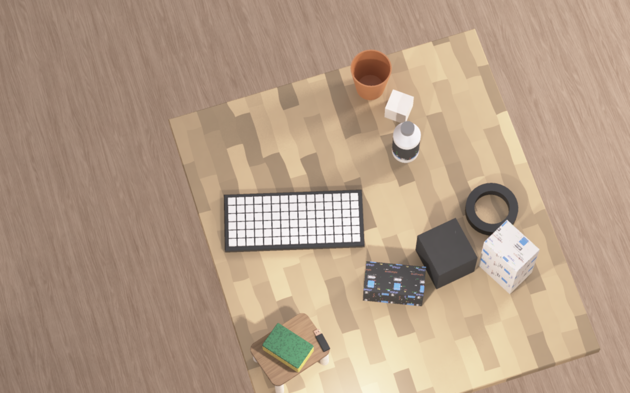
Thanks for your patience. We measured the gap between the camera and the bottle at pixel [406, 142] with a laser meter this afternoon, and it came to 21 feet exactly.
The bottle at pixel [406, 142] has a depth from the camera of 21 feet.
